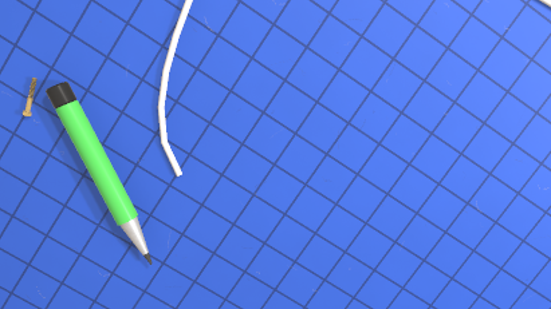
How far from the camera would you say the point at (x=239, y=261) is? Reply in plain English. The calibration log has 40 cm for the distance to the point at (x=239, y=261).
The point at (x=239, y=261) is at a depth of 40 cm.
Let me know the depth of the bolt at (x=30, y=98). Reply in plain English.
The bolt at (x=30, y=98) has a depth from the camera of 37.1 cm.
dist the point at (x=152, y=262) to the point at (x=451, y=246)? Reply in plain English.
Measured point to point, the point at (x=152, y=262) and the point at (x=451, y=246) are 22.5 cm apart.
